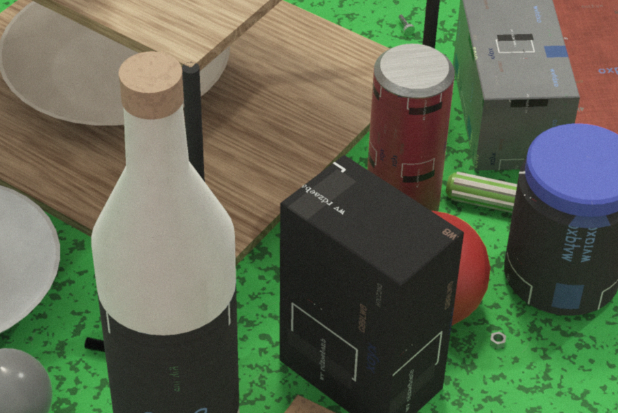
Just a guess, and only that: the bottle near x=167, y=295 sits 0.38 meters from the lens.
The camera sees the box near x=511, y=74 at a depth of 1.07 meters.
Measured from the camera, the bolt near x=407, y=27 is 1.2 meters away.
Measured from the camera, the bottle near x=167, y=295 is 0.77 meters away.
